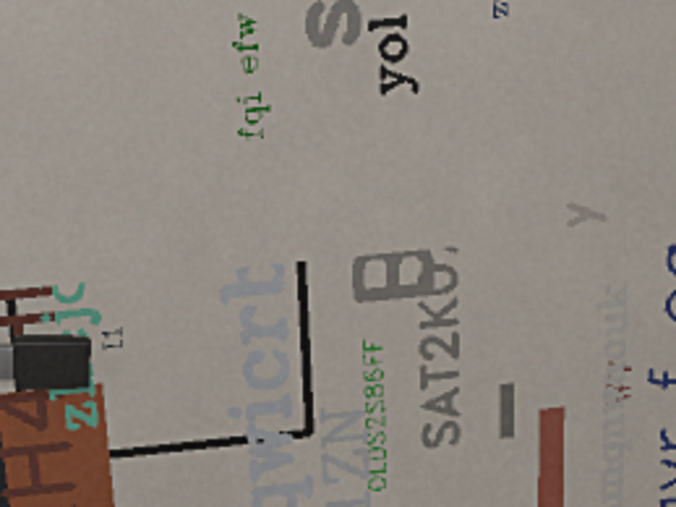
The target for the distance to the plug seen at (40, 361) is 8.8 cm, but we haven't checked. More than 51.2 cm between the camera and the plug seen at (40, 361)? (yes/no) No
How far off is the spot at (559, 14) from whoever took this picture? 39.4 cm
